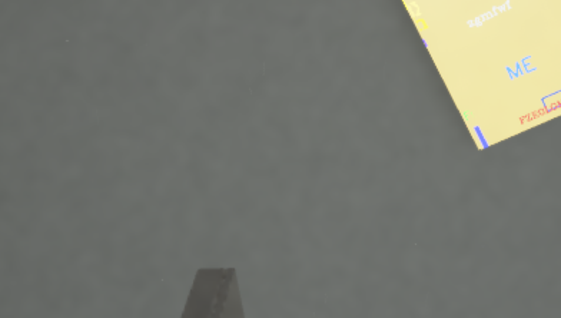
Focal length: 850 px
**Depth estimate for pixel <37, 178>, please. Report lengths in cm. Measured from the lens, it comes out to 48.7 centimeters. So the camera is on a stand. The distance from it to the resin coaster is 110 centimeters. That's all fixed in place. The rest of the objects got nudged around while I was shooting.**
48.7 centimeters.

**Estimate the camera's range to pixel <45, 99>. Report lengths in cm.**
46.2 centimeters.

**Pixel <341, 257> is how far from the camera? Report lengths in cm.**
49.5 centimeters.

